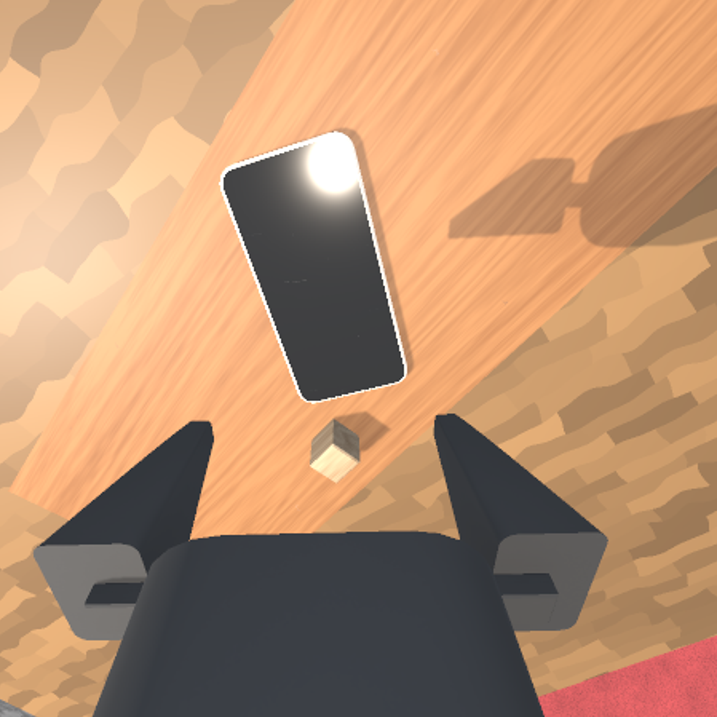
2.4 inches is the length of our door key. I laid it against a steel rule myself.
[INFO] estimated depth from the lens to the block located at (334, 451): 12 inches
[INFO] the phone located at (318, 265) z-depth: 11 inches
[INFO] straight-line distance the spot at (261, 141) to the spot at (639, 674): 53 inches
